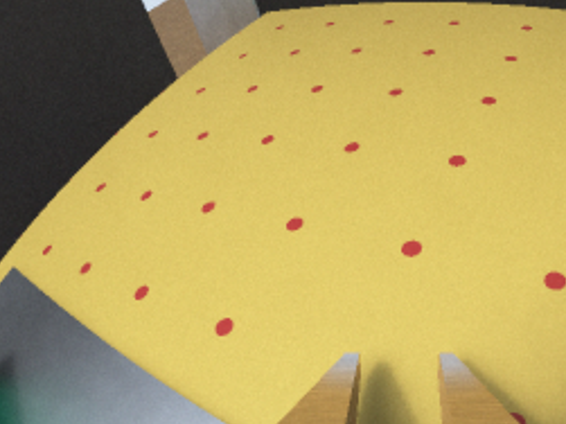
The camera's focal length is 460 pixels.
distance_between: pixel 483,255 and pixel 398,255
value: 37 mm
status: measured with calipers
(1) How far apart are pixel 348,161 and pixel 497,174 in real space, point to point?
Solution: 82 mm
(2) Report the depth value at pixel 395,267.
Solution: 190 mm
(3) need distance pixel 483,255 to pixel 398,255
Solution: 37 mm
